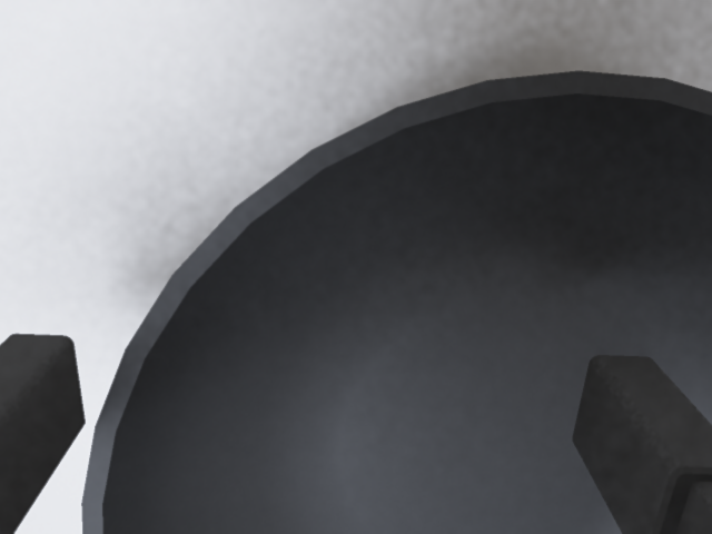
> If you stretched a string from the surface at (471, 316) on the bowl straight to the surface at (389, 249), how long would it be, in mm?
24 mm.
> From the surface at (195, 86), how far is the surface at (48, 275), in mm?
45 mm.
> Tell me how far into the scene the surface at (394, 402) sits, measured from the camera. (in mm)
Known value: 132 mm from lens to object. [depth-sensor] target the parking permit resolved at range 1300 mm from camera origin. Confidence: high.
132 mm.
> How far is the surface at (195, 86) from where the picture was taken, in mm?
115 mm.
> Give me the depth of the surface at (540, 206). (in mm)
117 mm.
